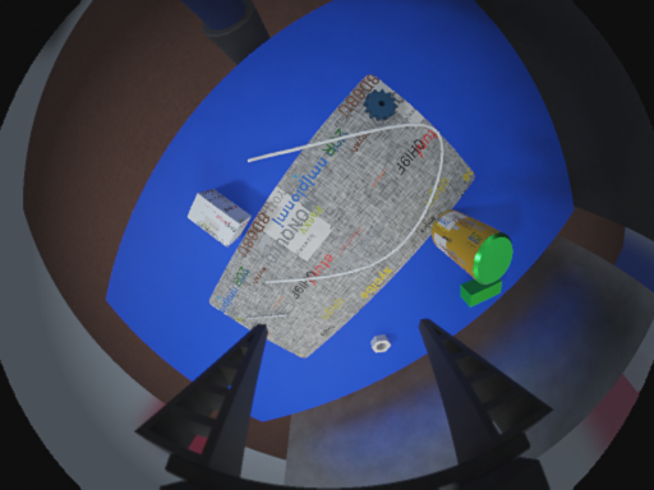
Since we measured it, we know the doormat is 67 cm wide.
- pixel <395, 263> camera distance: 32.7 cm
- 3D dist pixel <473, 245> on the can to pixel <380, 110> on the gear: 19.9 cm
